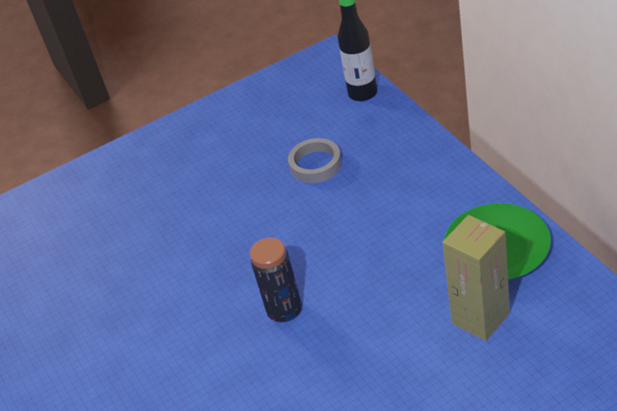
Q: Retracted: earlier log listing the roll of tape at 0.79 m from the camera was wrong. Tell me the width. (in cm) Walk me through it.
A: Depth ~ 200.7 cm
Opposite edges: (290, 165), (340, 155)
Size in the image = sqrt((340 - 290)**2 + (165 - 155)**2) = 51 px
Focal length ~ 1080 px
Physical size = depth * size in the image / focal length = 200.7 * 51 / 1080 = 9.5 cm
